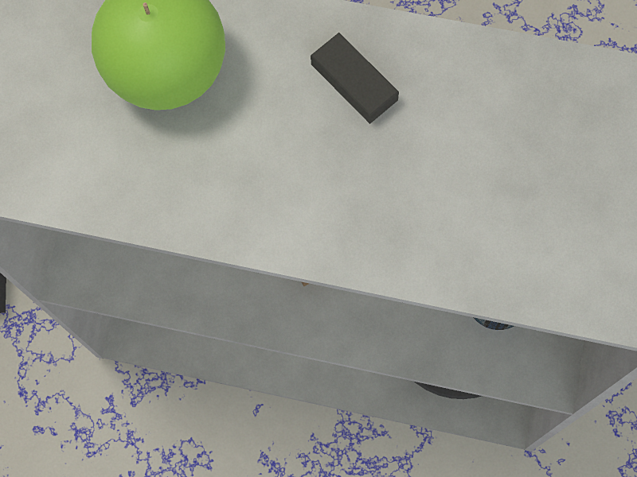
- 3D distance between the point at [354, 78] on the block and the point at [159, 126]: 13 cm
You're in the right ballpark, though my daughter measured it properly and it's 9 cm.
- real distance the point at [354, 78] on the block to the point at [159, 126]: 9 cm
